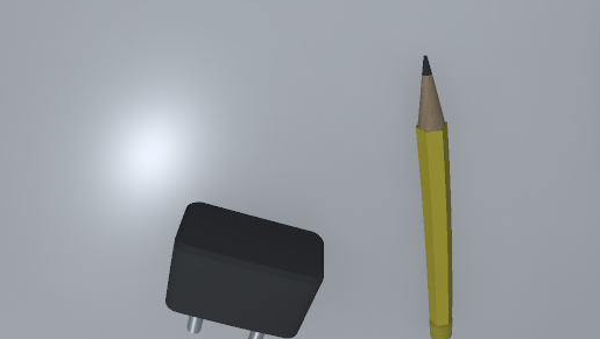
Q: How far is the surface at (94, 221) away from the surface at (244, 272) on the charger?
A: approx. 5.1 cm
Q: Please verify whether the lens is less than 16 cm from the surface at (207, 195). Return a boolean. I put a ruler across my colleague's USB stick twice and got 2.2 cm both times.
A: true
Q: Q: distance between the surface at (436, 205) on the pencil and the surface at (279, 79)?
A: approx. 4.8 cm
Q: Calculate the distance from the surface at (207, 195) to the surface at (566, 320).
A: approx. 13 cm
